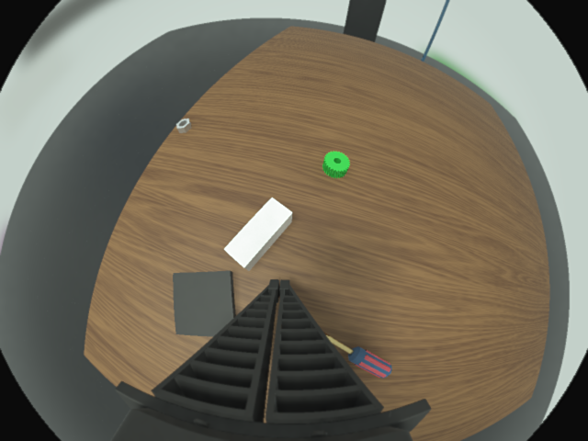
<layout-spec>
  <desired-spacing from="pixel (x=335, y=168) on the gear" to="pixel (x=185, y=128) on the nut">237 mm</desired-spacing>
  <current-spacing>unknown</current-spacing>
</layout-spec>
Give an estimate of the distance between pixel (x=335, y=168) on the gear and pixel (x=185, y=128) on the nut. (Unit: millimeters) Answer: 206 mm
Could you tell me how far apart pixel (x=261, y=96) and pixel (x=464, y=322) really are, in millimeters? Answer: 409 mm
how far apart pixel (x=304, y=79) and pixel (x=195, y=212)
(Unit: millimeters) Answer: 285 mm
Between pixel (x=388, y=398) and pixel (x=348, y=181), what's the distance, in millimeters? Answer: 233 mm
